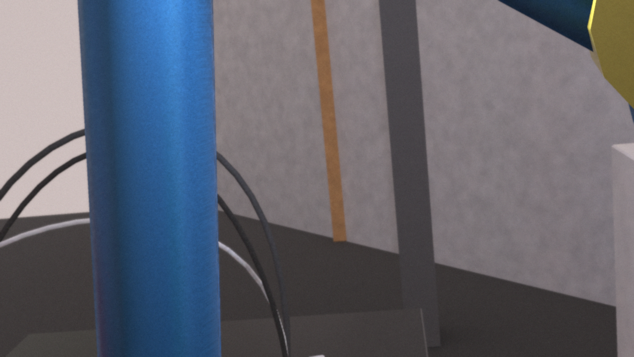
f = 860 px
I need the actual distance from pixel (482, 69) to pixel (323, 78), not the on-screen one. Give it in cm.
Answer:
94.2 cm.
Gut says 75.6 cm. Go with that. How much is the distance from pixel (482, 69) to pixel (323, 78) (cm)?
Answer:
94.2 cm.
